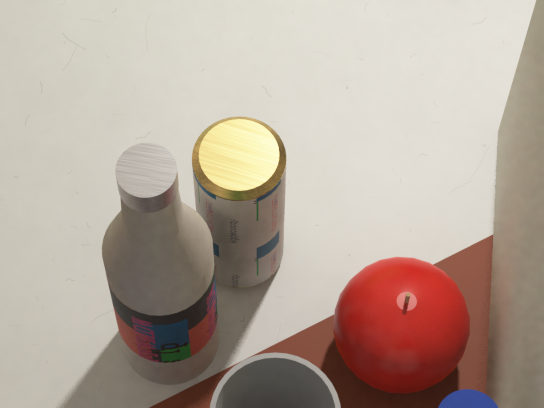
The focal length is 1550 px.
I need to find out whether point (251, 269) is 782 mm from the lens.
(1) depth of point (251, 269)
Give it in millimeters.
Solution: 948
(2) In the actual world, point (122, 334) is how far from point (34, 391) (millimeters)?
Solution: 78
